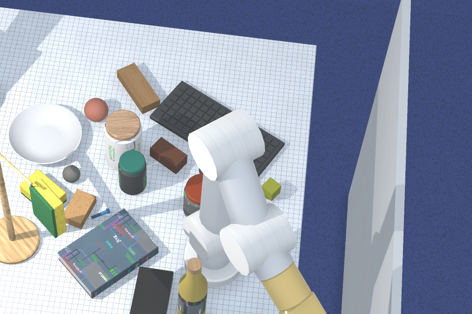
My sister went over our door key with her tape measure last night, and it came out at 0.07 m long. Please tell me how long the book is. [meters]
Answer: 0.19 m
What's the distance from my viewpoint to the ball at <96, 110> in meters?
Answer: 2.84 m
